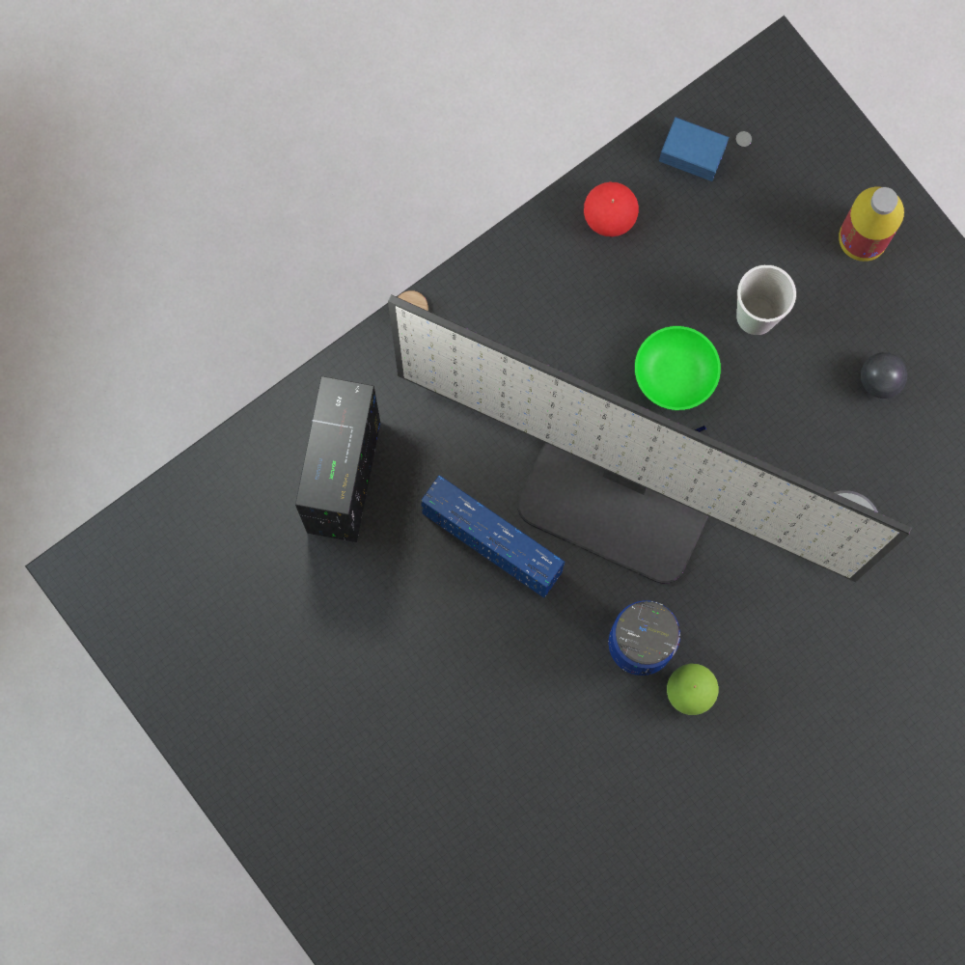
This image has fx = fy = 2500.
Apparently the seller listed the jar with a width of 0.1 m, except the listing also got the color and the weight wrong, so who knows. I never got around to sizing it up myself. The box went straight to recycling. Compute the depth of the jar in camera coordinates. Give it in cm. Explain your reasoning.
Physical span ≈ 7.6 cm
Endpoints: (614, 623), (673, 652)
Span in the image = √((673 - 614)² + (652 - 623)²) = 66 px
Distance from the camera = focal length · physical span / span in the image = 2500 · 7.6 / 66 = 287.9 cm
